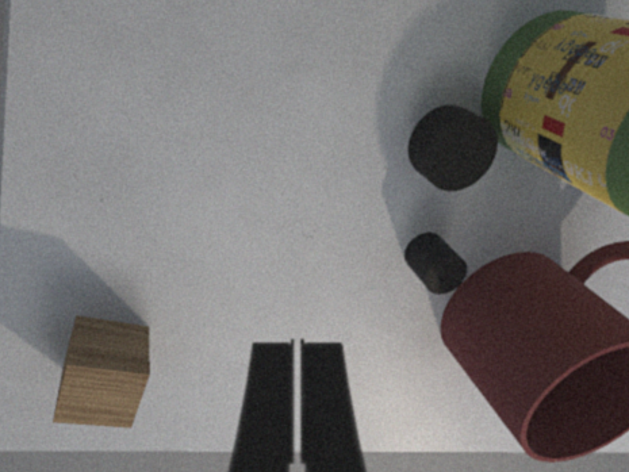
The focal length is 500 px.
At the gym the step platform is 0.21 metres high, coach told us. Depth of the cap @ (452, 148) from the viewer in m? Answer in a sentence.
I'd say 0.221 metres.
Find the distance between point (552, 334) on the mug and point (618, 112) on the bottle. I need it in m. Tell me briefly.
Roughly 0.111 metres in a straight line.
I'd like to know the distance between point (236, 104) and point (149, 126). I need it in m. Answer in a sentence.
They're about 0.035 metres apart.
